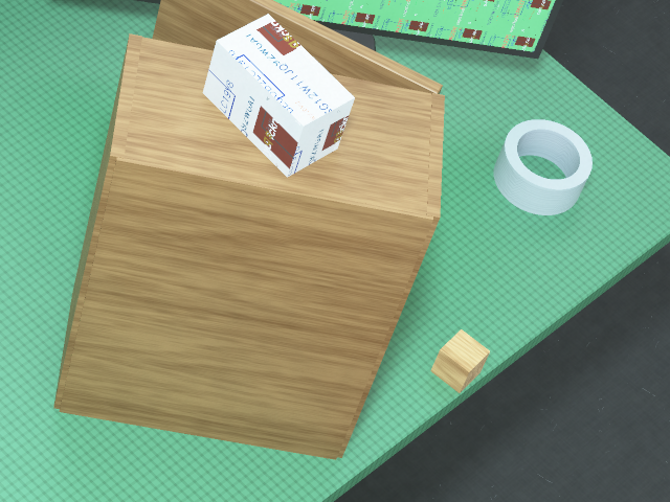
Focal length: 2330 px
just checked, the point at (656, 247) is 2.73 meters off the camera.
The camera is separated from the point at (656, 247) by 2.73 meters.
